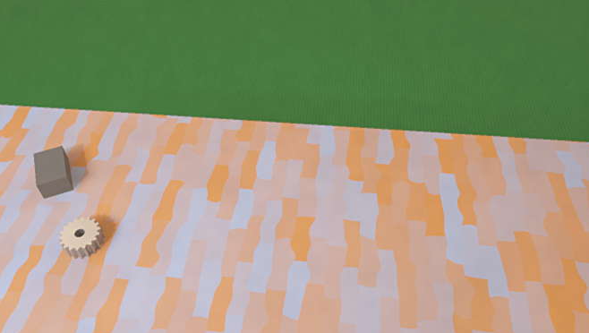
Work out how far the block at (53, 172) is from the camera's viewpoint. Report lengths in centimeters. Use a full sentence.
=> The camera is separated from the block at (53, 172) by 54.3 centimetres.
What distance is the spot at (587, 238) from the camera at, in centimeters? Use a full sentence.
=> Seen from the camera, the spot at (587, 238) lies at a depth of 51 centimetres.
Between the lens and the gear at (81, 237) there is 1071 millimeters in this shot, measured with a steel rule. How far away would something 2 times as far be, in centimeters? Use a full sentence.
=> That comes to 214.2 centimetres.
